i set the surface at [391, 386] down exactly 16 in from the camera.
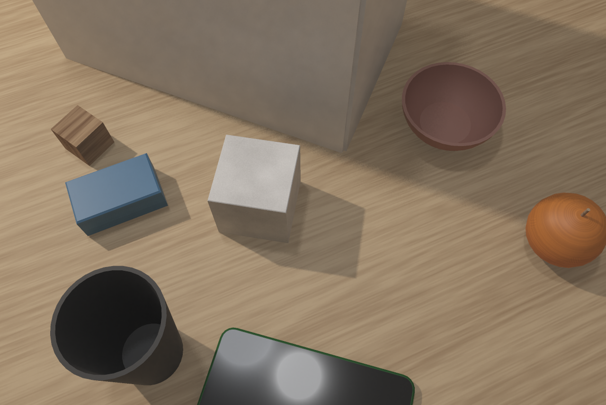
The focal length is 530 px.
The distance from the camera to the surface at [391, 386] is 16 in.
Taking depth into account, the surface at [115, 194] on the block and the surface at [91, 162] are 2.7 in apart.
